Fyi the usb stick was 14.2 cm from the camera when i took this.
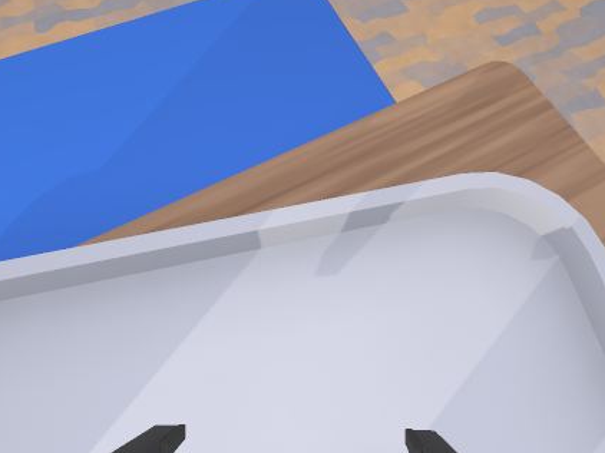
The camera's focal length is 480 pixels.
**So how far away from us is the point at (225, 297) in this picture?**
About 19.4 cm.

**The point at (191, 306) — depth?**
About 19.3 cm.

